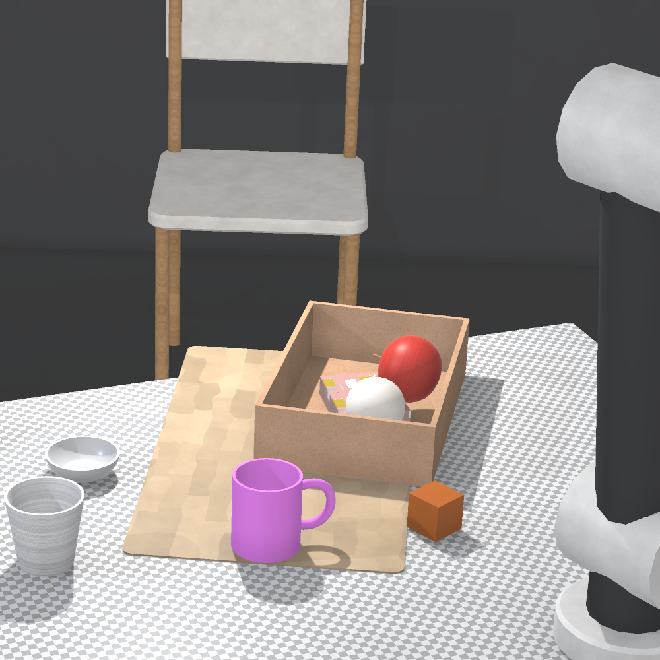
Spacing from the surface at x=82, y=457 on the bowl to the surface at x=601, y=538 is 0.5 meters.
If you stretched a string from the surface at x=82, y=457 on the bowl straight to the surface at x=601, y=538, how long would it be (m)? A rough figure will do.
0.5 meters
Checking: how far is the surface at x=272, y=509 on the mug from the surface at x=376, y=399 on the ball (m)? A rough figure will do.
0.2 meters
